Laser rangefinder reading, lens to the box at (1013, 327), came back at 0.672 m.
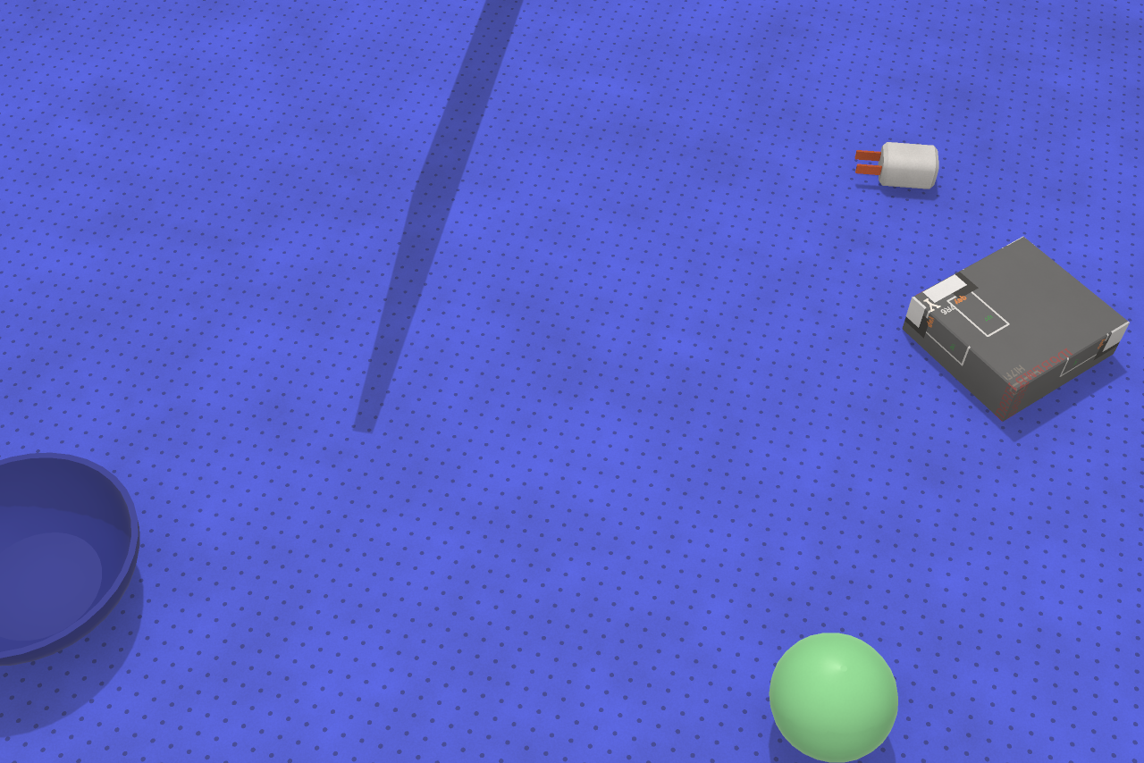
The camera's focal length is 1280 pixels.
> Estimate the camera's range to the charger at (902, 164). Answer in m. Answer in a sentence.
The camera sees the charger at (902, 164) at a depth of 0.763 m.
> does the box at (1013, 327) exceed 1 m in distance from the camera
No
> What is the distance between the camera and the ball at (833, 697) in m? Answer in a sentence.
Measured from the camera, the ball at (833, 697) is 0.518 m away.
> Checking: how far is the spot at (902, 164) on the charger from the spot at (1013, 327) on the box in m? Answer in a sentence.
The distance from the spot at (902, 164) on the charger to the spot at (1013, 327) on the box is 0.14 m.
